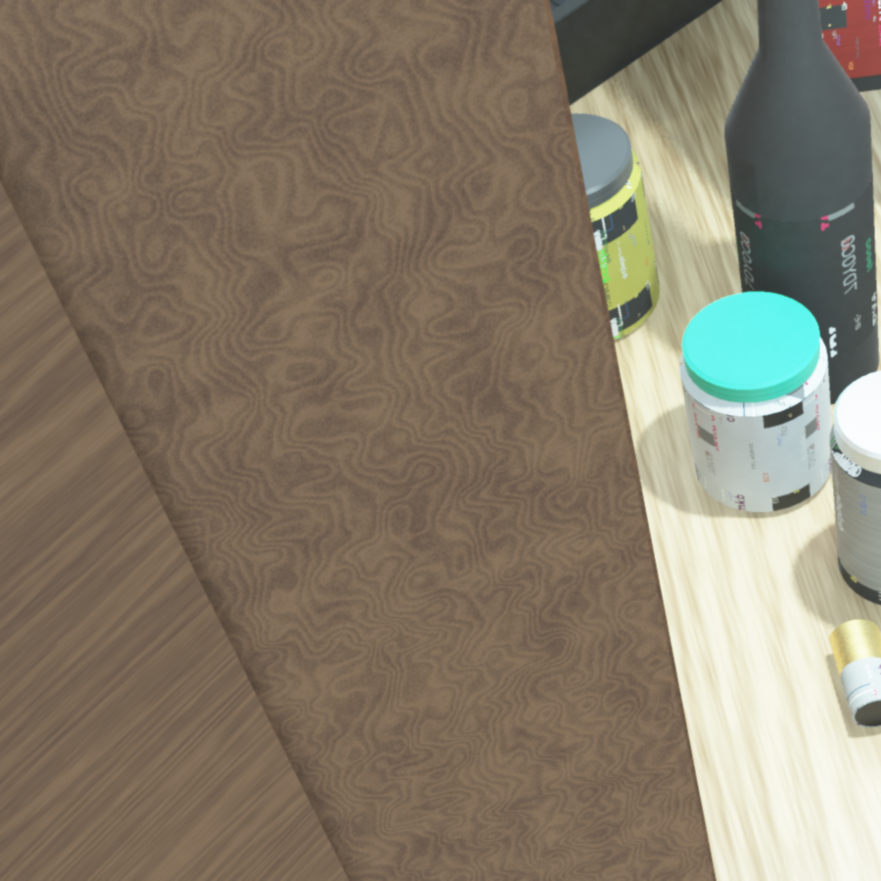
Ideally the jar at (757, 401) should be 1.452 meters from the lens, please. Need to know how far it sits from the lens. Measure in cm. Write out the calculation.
Physical size ≈ 12.5 cm
Opposite edges: (746, 292), (766, 511)
Apparent size = sqrt((766 - 746)^2 + (511 - 292)^2) = 220 px
Focal length ≈ 1800 px
Depth = focal length * physical size / apparent size = 1800 * 12.5 / 220 = 102.3 cm
